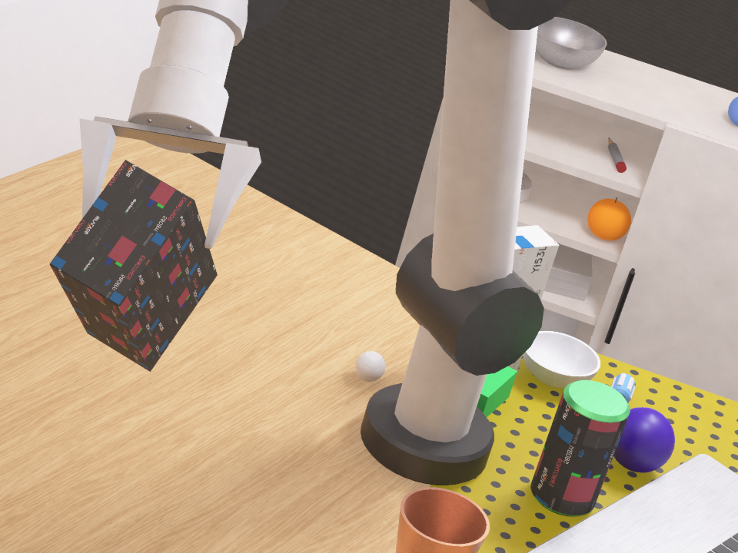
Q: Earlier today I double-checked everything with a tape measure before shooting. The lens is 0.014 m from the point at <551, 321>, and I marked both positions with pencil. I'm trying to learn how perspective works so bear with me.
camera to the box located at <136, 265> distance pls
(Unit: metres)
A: 1.41 m
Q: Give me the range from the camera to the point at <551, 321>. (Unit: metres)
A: About 3.47 m, going by the photo. Is 0.014 m a typo?
